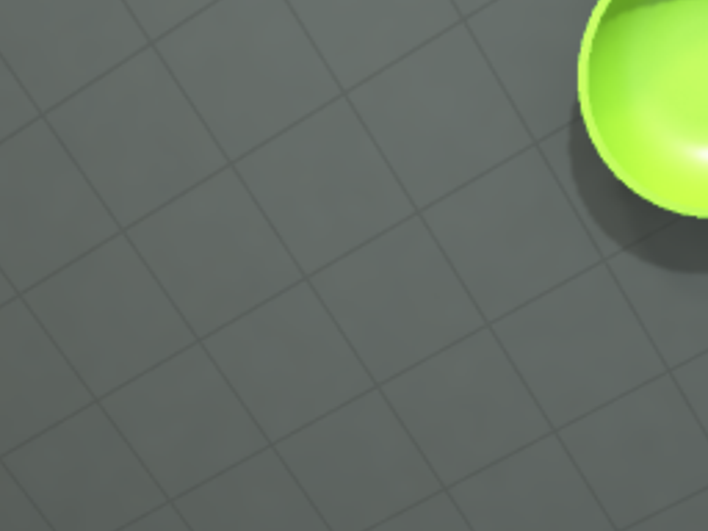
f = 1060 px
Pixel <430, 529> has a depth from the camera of 42.4 cm.
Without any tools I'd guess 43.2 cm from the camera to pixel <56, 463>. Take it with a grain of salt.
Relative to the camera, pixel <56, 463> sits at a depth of 44.6 cm.
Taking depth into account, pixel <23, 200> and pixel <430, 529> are 20.2 cm apart.
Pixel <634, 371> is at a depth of 39.2 cm.
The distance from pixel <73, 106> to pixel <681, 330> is 24 cm.
